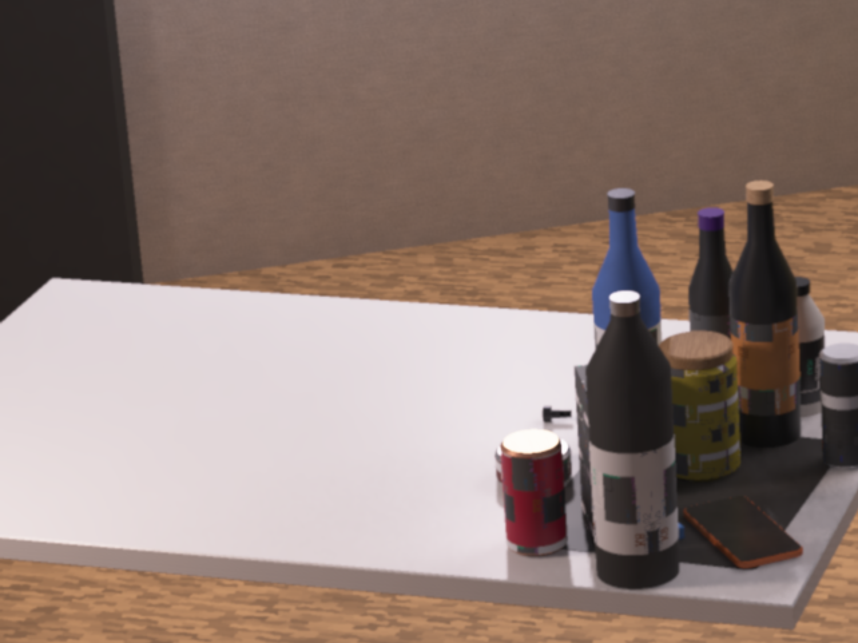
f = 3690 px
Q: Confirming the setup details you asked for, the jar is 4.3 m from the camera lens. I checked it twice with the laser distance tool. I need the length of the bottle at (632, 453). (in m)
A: 0.34 m.
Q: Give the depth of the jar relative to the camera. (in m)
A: 4.3 m.
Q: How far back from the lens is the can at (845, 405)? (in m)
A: That's 4.32 m.
